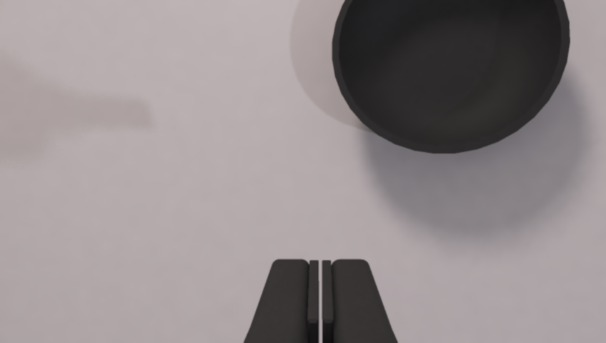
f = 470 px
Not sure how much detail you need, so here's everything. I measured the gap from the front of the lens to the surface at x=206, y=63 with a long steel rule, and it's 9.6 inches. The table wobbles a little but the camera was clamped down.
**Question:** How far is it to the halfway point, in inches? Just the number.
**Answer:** 4.8

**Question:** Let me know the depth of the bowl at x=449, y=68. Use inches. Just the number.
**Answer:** 8.2

